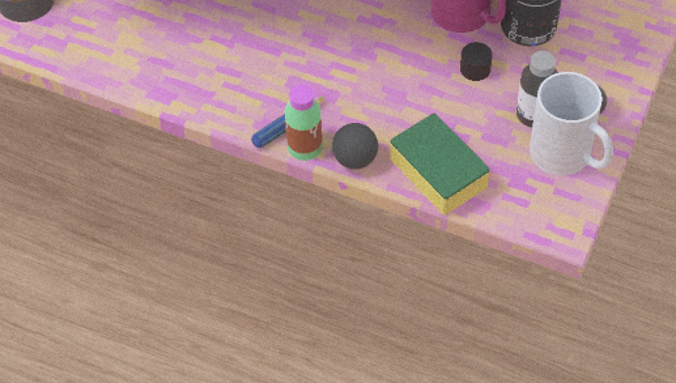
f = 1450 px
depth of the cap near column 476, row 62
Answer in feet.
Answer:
about 6 feet
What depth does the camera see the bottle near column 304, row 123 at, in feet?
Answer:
about 5.7 feet
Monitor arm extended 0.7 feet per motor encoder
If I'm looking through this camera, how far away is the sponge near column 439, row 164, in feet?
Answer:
about 5.7 feet
